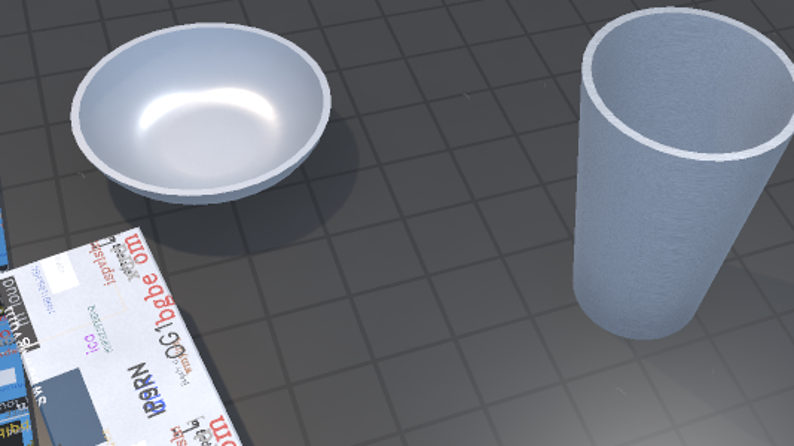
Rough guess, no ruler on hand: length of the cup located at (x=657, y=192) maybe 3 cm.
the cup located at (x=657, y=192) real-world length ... 12 cm
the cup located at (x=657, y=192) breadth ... 6 cm
